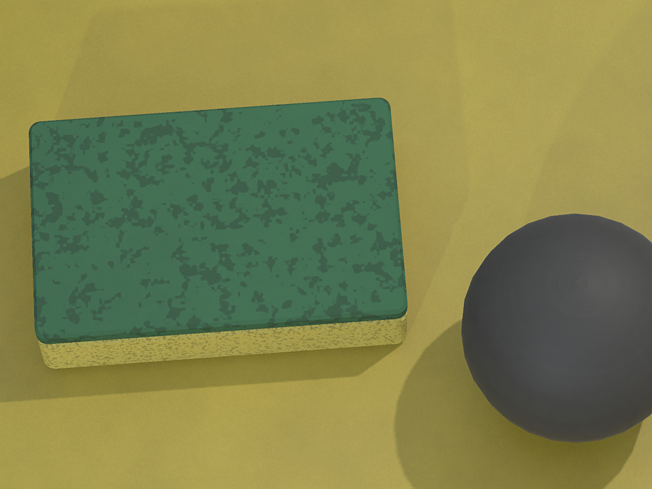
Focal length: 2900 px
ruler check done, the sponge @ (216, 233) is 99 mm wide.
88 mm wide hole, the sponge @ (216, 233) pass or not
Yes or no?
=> no
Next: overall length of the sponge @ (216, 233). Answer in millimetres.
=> 145 mm
